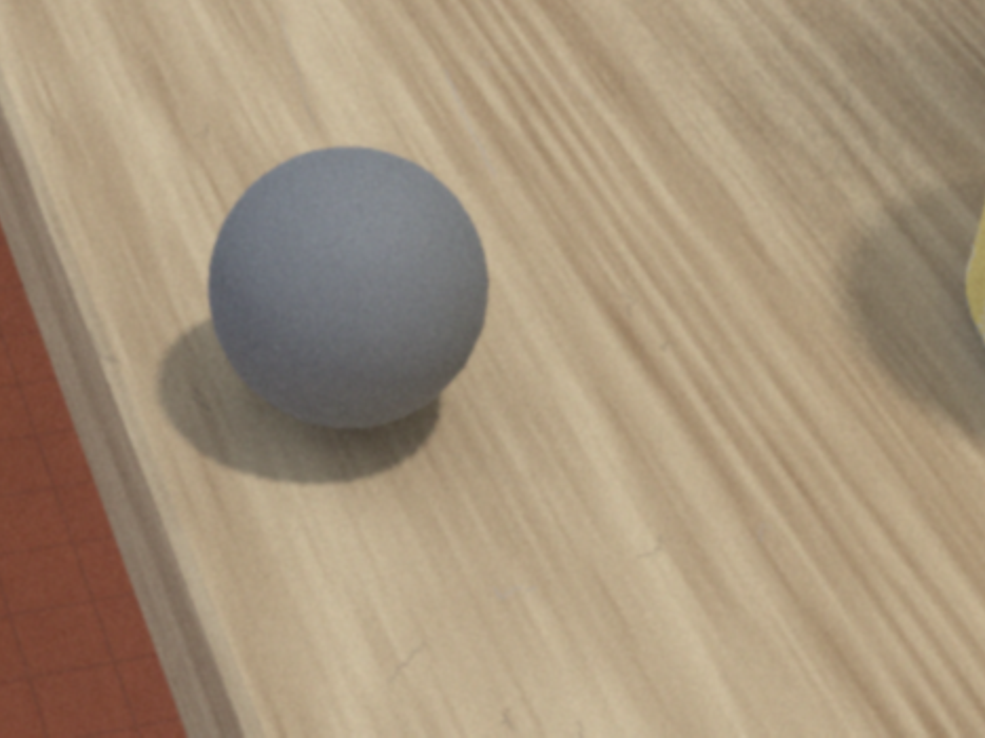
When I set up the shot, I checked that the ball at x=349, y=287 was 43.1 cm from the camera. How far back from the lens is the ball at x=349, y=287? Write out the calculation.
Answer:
Depth = 43.1 cm, as given
Answer: 43.1 cm
